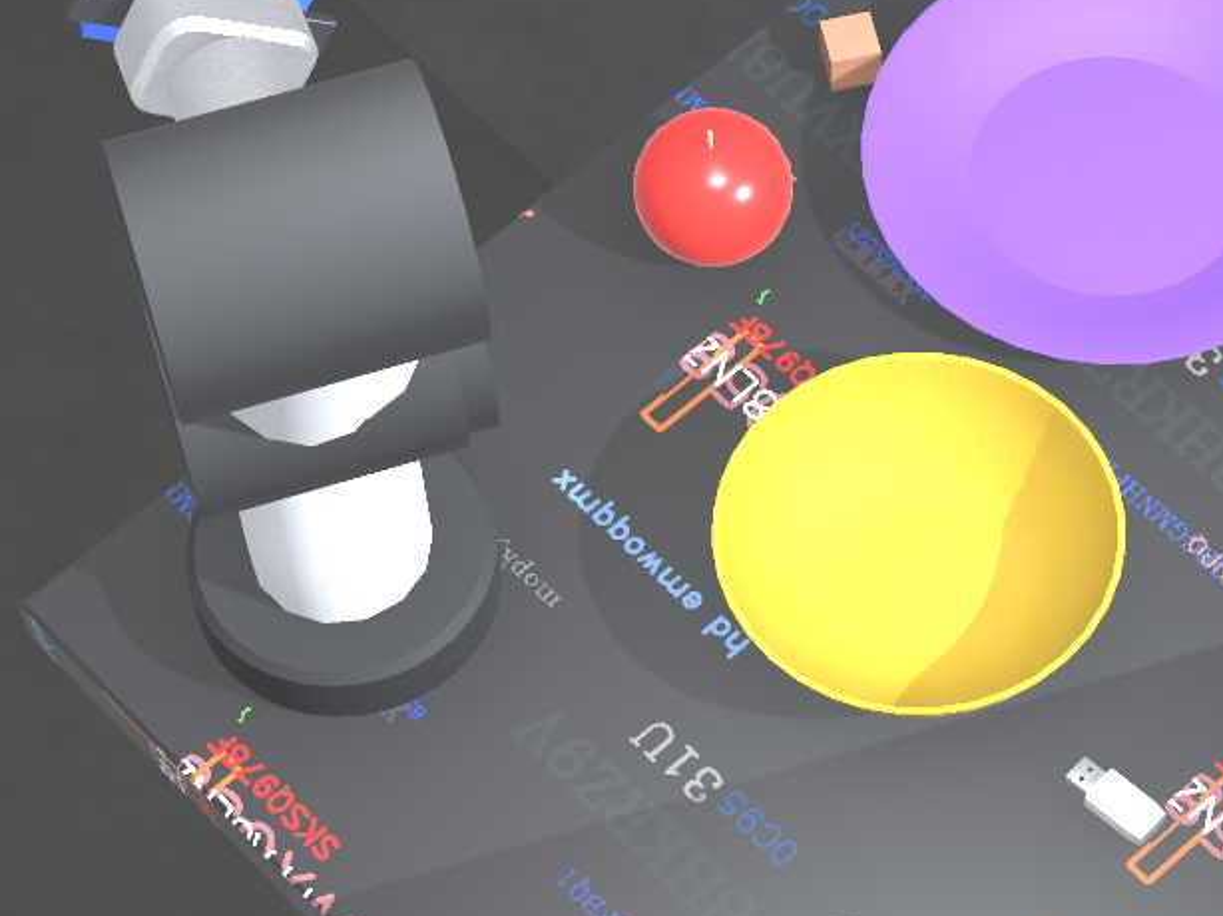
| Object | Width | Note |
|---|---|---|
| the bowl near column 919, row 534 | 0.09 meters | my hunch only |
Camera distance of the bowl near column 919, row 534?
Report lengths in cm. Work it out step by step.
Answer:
Real size ≈ 16.5 cm
Opposite edges: (714, 534), (1124, 534)
Size in the image = 1124 - 714 = 410 px
Focal length ≈ 4640 px
Distance from the camera = focal length * real size / size in the image = 4640 * 16.5 / 410 = 186.7 cm
